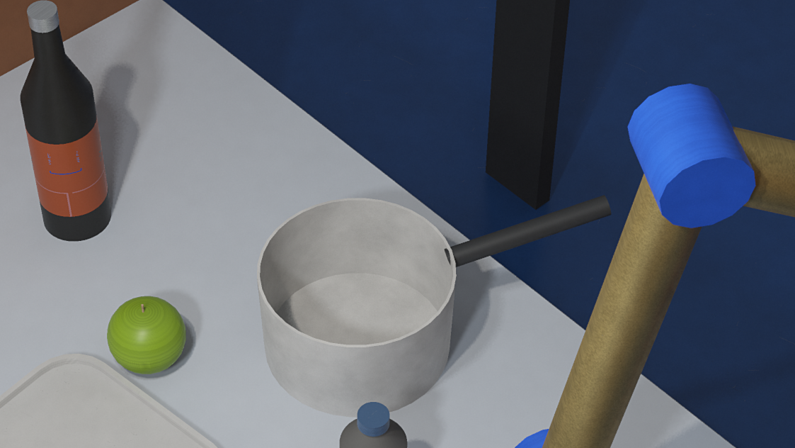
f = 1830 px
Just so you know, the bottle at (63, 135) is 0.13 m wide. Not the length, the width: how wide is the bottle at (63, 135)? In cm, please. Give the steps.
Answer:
True span = 13.0 cm (your figure)
So the width is 13.0 cm.
